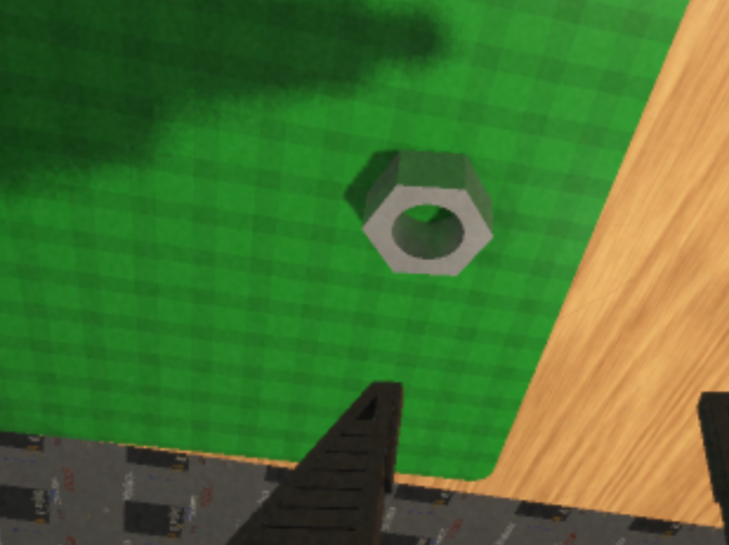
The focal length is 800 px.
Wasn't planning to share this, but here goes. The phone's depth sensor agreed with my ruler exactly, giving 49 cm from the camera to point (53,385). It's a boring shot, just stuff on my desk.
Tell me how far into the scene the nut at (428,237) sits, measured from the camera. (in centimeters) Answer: 37.4 cm from the camera.
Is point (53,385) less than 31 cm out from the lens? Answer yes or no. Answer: No
